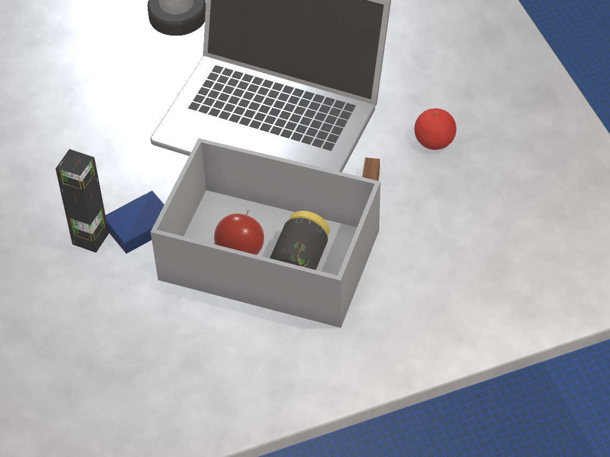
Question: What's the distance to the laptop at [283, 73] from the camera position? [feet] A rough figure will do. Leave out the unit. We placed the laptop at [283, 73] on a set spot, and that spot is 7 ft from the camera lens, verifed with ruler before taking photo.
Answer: 7

